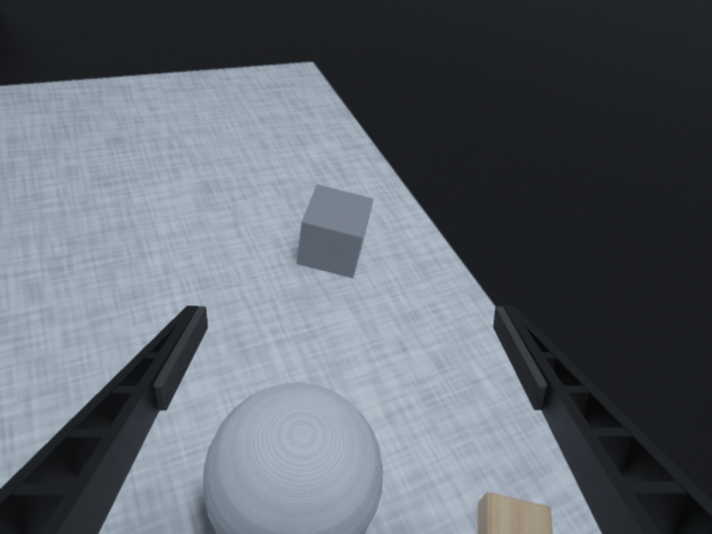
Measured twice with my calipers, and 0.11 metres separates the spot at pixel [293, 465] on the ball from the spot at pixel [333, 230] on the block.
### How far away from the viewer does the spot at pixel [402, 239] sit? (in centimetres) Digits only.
26.3

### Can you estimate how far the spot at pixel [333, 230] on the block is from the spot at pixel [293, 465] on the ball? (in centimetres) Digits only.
11

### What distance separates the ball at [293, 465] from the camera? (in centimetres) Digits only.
13.3

